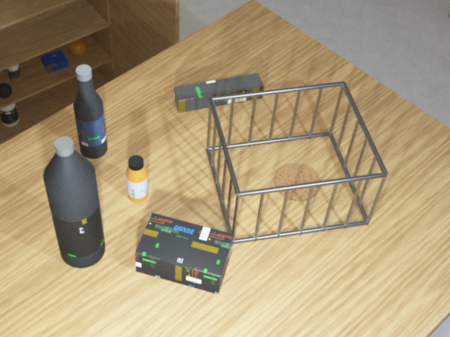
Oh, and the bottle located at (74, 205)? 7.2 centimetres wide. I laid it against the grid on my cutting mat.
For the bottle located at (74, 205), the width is 7.2 centimetres.
